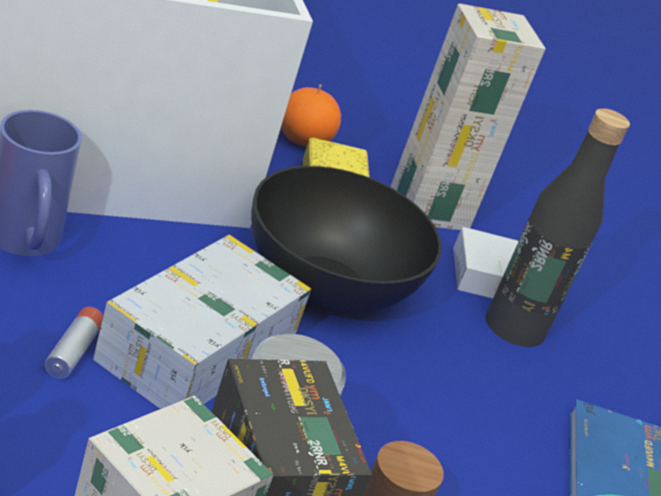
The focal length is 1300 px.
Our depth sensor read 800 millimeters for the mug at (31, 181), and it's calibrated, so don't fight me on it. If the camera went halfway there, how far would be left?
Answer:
That would be 400 millimeters.
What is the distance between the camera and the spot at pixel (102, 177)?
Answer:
The camera is separated from the spot at pixel (102, 177) by 873 millimeters.
